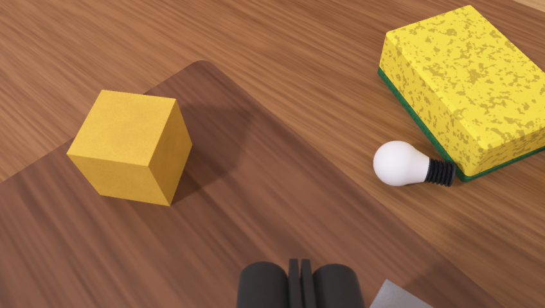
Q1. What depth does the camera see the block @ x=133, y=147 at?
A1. around 211 millimetres

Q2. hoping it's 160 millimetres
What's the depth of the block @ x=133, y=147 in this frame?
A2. around 211 millimetres

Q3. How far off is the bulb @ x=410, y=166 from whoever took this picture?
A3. around 224 millimetres

